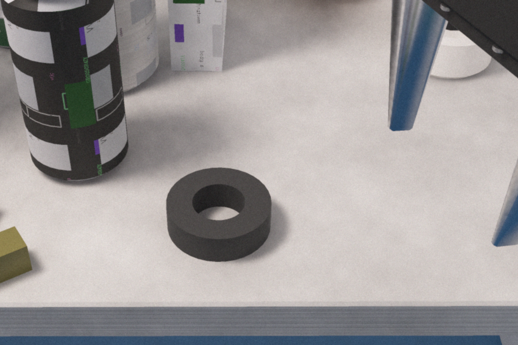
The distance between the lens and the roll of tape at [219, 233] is 20.1 inches.
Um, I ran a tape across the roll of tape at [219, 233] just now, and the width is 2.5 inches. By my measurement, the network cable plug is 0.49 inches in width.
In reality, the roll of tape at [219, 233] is 2.5 inches wide.
